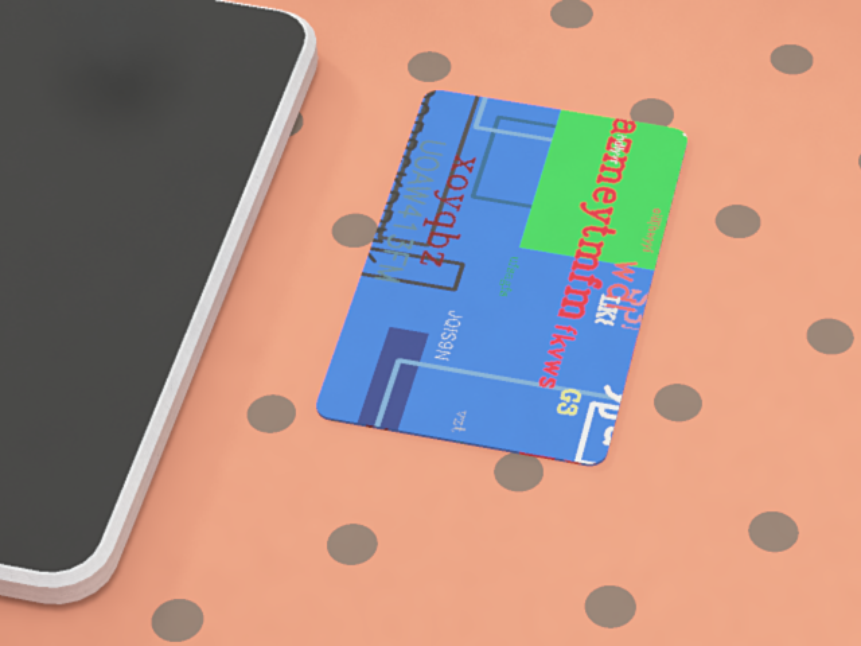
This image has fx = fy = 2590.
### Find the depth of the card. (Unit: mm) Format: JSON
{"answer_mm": 491}

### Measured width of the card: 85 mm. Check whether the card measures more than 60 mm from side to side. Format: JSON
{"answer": true}

